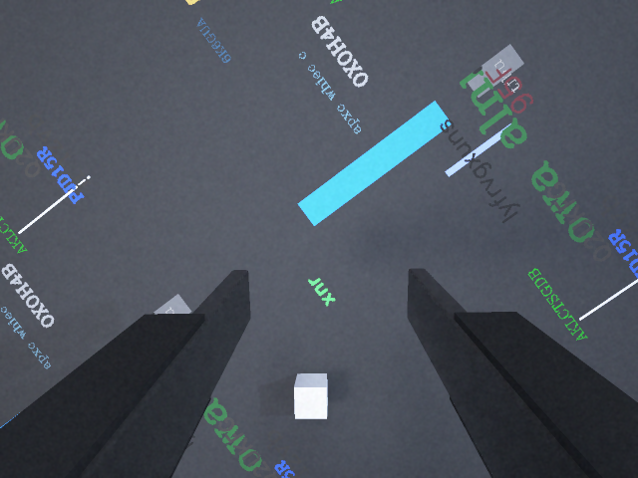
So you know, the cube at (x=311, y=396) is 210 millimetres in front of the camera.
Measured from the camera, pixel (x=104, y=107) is 224 millimetres away.
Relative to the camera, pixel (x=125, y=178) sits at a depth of 226 millimetres.
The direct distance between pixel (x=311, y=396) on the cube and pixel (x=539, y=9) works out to 255 millimetres.
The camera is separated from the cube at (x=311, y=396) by 210 millimetres.
